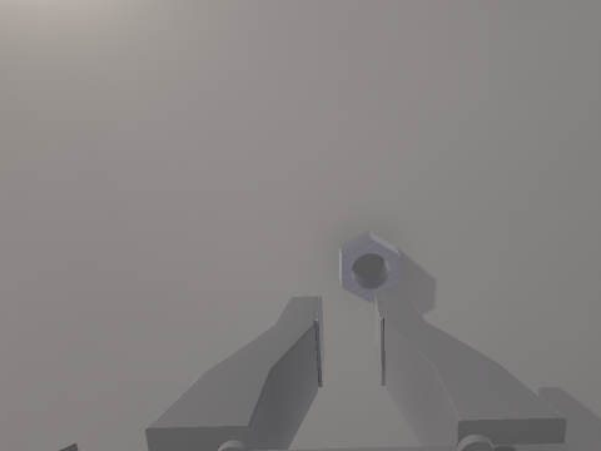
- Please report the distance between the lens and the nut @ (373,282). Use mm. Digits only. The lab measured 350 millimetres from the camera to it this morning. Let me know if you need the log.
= 350
